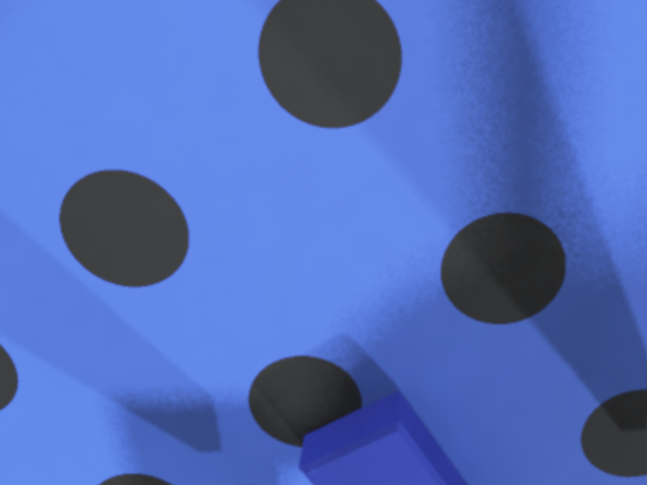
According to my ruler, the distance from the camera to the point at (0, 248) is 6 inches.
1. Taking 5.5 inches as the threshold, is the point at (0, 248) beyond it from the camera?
yes
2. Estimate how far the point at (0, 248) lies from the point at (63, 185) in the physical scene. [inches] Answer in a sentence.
In the real scene, the point at (63, 185) and the point at (0, 248) are separated by 0.9 inches, point to point.
